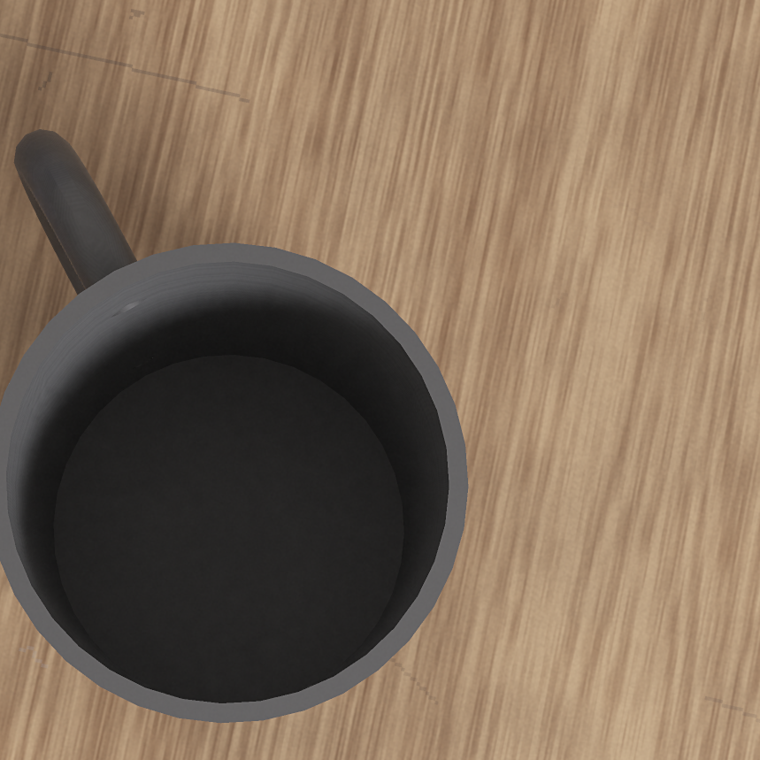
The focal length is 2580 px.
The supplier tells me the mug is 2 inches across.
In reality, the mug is 2 inches wide.
